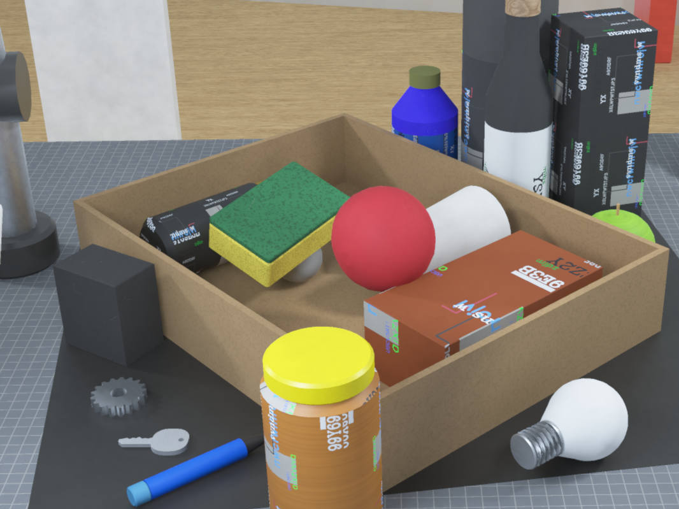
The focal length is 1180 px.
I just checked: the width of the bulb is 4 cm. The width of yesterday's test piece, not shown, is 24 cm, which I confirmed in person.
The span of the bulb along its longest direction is 6 cm.
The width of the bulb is 4 cm.
